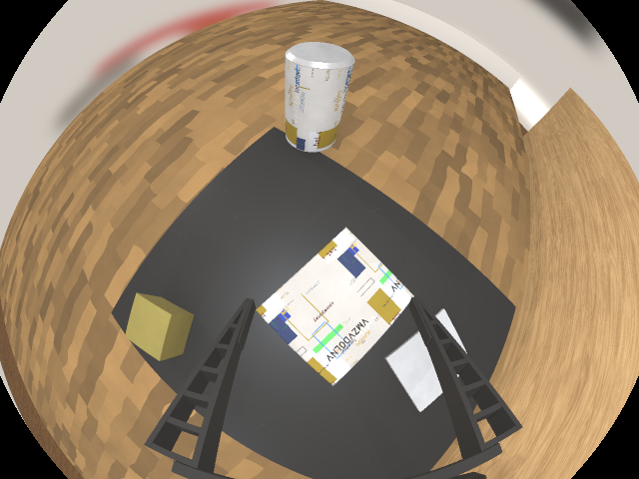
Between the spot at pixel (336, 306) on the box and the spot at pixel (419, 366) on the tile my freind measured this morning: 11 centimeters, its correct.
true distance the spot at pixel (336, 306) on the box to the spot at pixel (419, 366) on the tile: 11 centimeters
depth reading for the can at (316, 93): 14.4 centimeters
